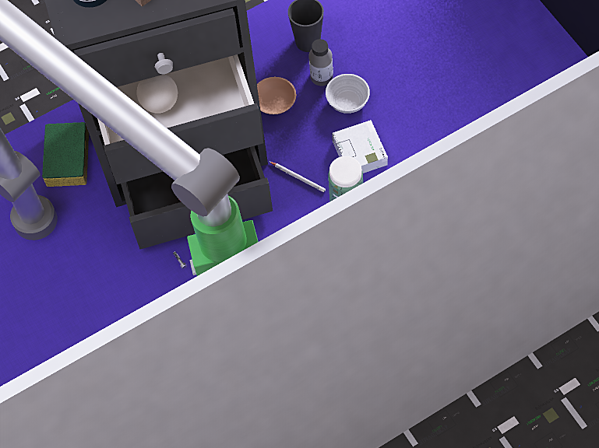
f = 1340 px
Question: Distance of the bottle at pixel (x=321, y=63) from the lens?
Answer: Looks like 2.48 metres.

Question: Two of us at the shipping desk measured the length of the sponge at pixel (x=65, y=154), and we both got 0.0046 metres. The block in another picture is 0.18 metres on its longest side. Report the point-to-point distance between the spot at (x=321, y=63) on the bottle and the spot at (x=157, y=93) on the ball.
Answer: Roughly 0.42 metres.

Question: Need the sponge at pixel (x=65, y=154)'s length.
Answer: That 0.0046 metres doesn't fit this picture. I'd estimate 0.12 metres.

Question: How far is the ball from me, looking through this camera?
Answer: 2.16 metres from the camera.

